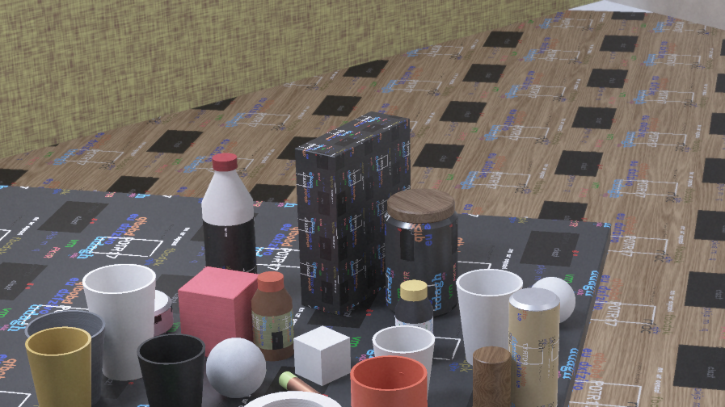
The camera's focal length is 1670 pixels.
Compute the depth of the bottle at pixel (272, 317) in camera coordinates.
1.91 m
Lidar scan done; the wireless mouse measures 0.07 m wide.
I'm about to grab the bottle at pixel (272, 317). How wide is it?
0.05 m
